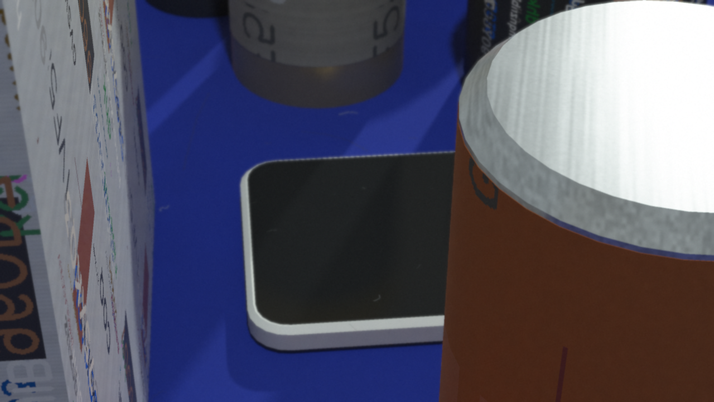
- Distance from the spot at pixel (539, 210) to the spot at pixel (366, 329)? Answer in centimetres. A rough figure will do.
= 15
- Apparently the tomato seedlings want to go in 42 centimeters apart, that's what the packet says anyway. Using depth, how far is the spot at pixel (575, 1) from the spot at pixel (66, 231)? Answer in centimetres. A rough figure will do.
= 22
